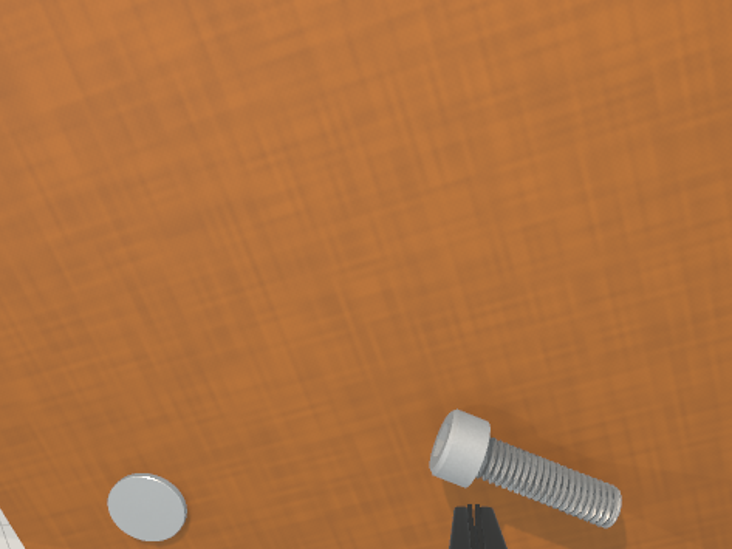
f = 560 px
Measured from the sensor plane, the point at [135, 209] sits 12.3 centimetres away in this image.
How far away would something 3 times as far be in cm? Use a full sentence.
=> That comes to 36.9 centimetres.
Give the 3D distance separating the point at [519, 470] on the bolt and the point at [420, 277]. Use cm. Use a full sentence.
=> The Euclidean distance from the point at [519, 470] on the bolt to the point at [420, 277] measures 4.6 centimetres.
